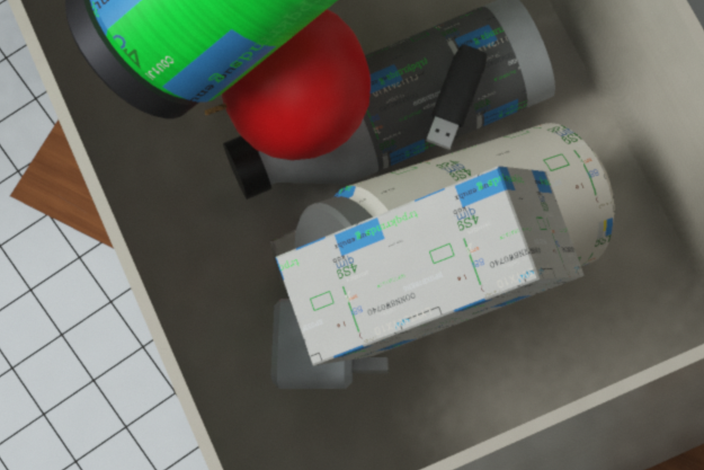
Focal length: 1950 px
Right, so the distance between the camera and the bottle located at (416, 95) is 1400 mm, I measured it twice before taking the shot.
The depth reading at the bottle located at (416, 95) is 1400 mm.
